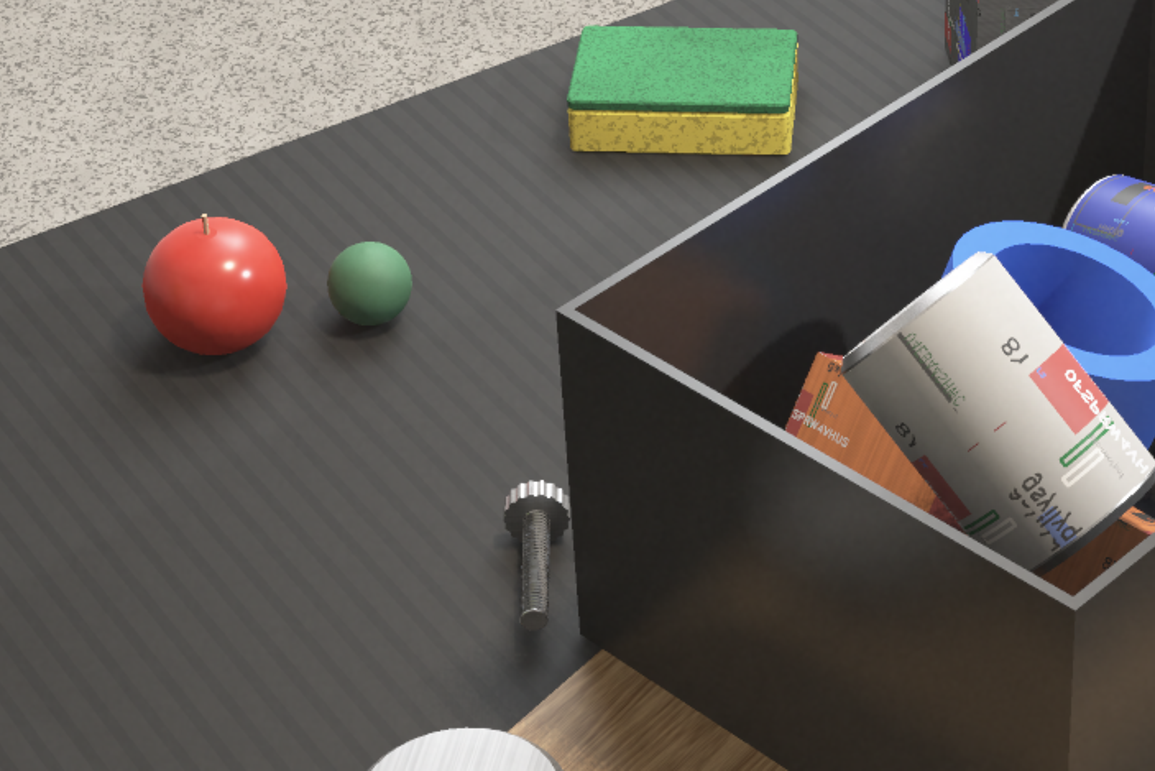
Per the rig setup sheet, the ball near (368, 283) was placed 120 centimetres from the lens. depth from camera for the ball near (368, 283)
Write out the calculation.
Distance from the camera = 120.0 cm (your figure)
There's nothing to calculate: the depth is 120.0 cm.
